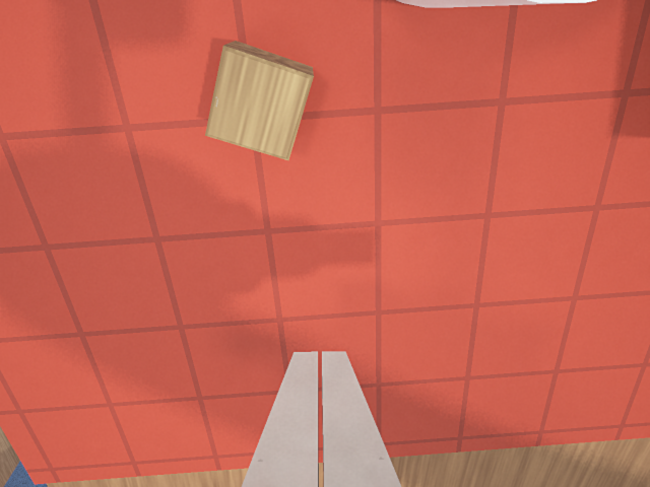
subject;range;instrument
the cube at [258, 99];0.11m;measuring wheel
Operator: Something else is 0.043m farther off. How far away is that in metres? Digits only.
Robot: 0.153
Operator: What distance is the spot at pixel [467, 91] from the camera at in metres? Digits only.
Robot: 0.133
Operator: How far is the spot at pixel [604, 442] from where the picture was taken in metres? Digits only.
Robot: 0.214
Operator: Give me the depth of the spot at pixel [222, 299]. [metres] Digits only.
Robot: 0.165
